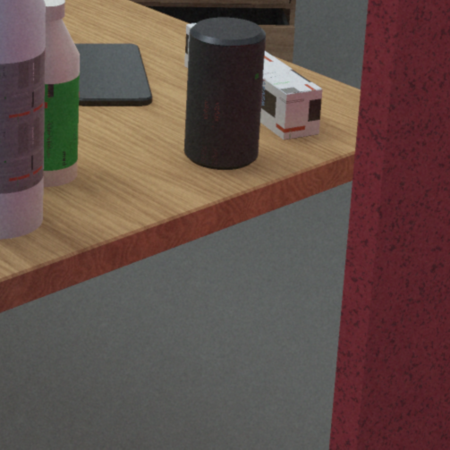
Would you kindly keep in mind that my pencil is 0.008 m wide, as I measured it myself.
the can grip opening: 0.06 m
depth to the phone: 1.61 m
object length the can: 0.13 m
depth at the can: 1.39 m
